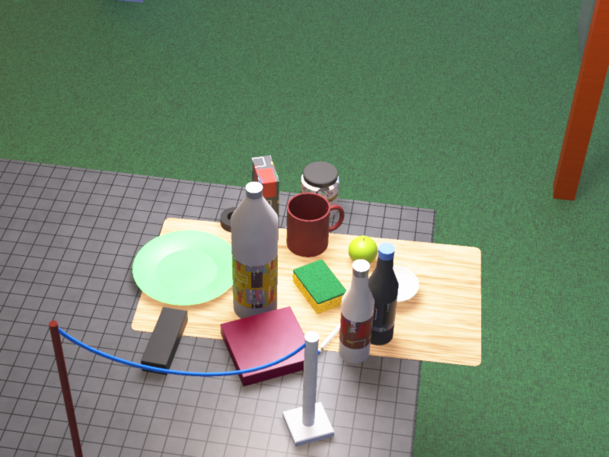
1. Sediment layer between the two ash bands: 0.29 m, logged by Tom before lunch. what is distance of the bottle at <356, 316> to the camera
1.99 m
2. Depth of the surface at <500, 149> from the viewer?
3.7 m
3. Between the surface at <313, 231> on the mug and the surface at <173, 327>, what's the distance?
0.35 m
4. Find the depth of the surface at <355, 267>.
1.94 m
